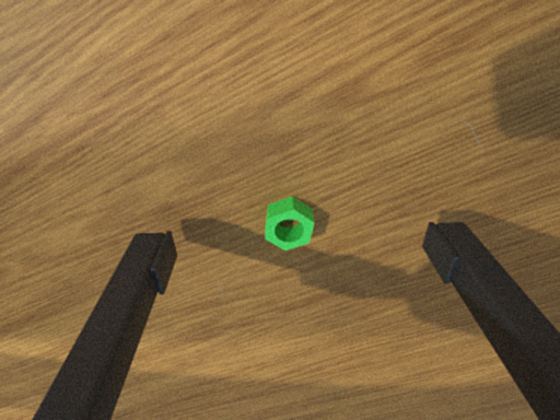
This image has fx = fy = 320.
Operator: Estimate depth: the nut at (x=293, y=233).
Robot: 0.142 m.
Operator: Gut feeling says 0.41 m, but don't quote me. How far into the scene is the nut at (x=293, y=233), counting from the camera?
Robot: 0.142 m.
